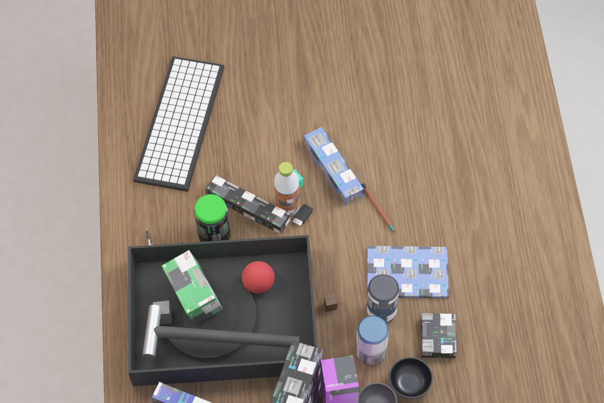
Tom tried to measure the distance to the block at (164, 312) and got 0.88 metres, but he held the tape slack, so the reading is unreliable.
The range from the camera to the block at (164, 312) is 2.9 metres.
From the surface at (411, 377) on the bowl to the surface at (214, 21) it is 1.06 metres.
